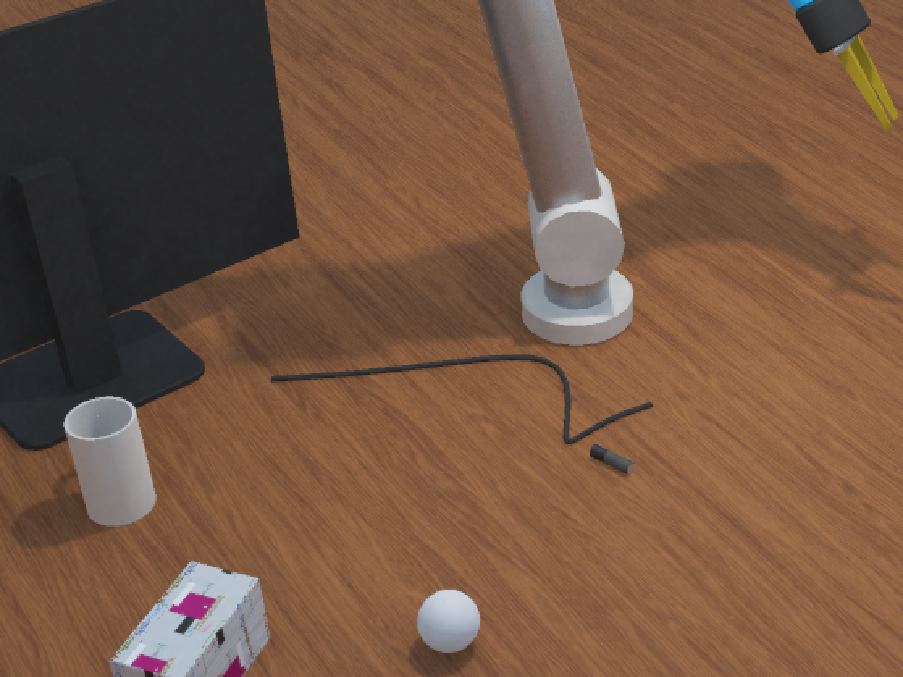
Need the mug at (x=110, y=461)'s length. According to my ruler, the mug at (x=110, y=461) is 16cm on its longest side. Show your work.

Real size: about 16.0 cm, as given
Answer: 16.0 cm
